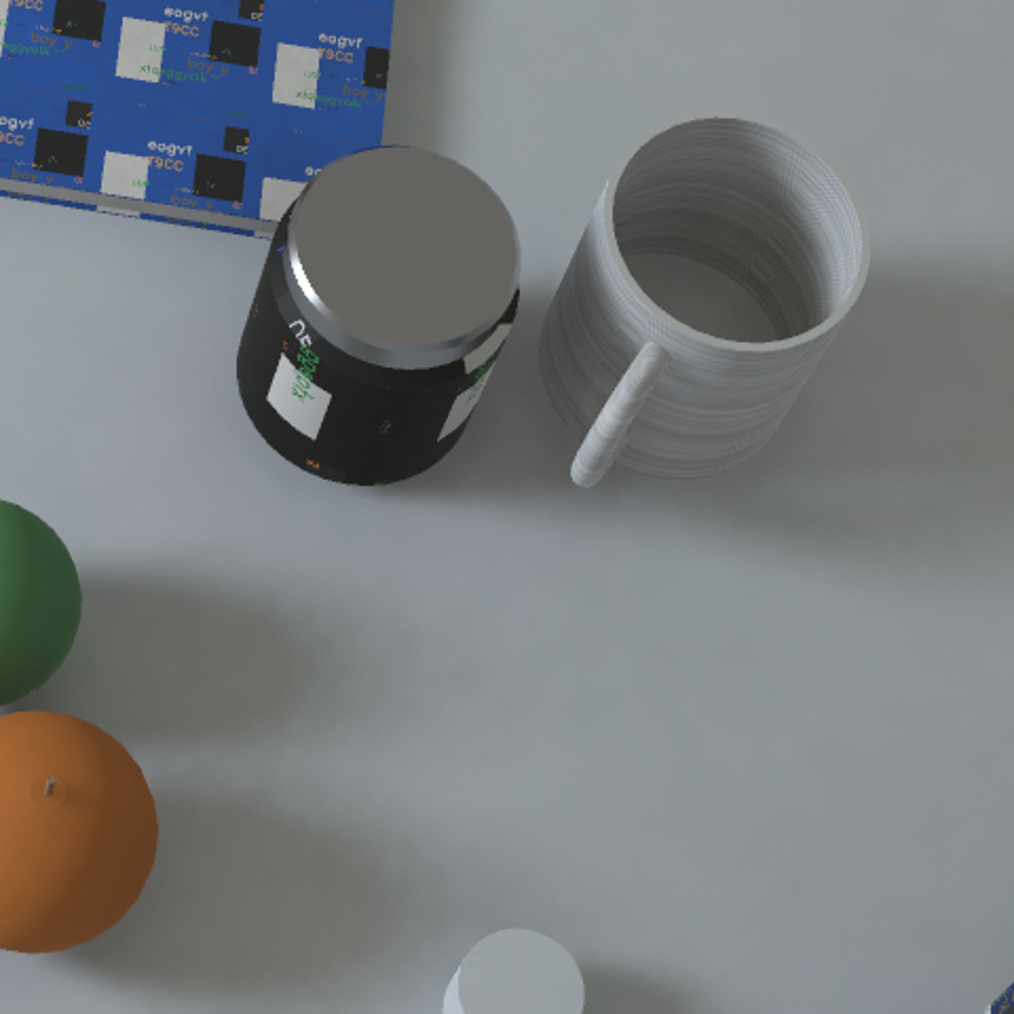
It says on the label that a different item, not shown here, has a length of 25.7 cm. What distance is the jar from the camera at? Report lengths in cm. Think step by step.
Physical span: about 11.7 cm
Edges: (326, 479), (435, 152)
Span in the image = sqrt((435 - 326)^2 + (479 - 152)^2) = 345 px
Focal length: about 3800 px
Depth = focal length * physical span / span in the image = 3800 * 11.7 / 345 = 128.9 cm
